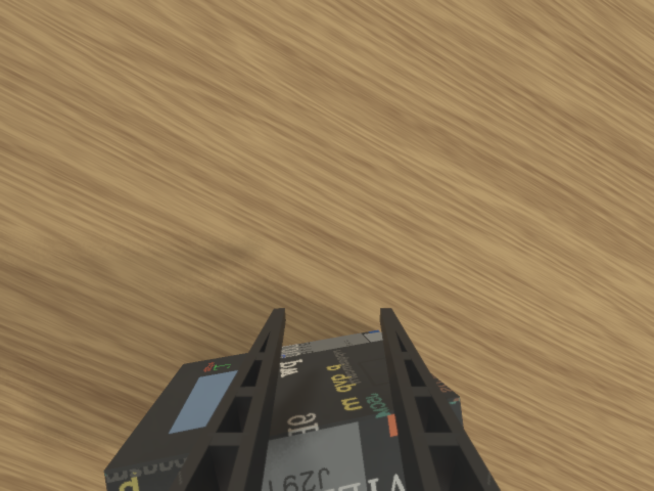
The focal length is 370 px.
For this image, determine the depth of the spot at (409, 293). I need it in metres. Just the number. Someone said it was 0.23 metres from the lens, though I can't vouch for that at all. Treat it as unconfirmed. 0.198
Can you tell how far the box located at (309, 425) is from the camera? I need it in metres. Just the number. 0.105
